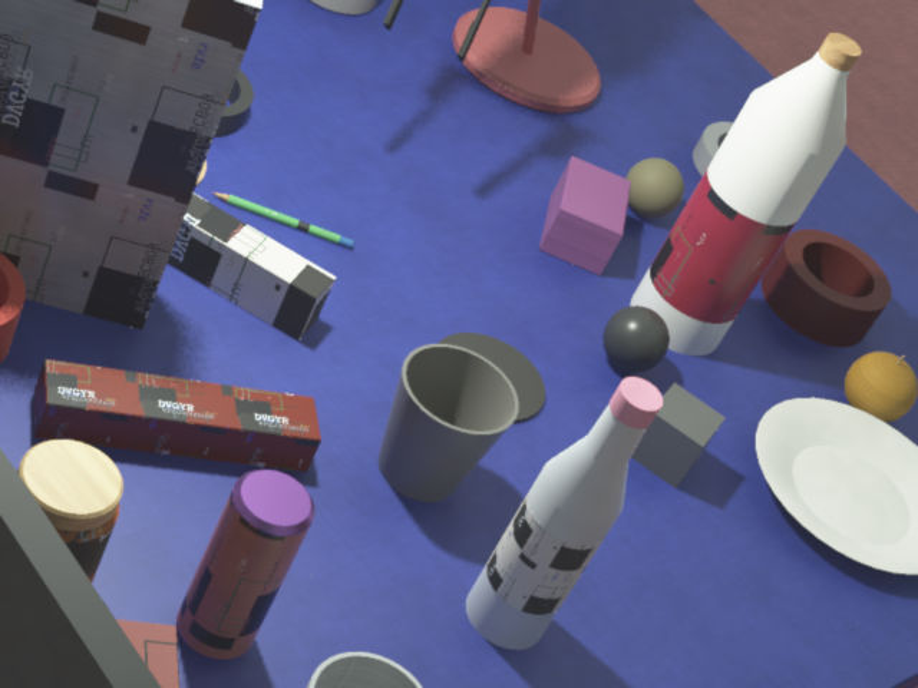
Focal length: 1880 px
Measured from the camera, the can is 1.157 m away.
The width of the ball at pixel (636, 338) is 0.054 m.
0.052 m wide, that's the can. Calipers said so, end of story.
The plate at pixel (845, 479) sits 1.61 m from the camera.
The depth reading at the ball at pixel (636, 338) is 1.573 m.
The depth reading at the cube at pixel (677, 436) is 1.498 m.
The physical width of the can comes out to 0.052 m.
